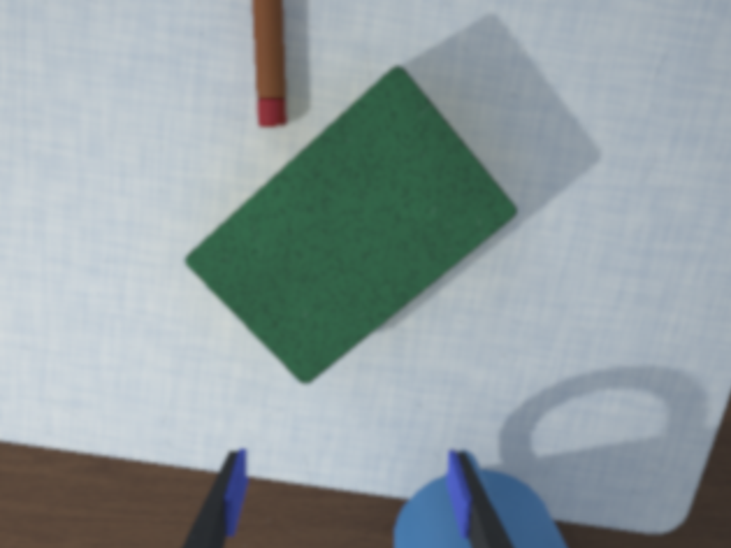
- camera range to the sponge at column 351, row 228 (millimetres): 232
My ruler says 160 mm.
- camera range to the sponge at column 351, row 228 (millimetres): 160
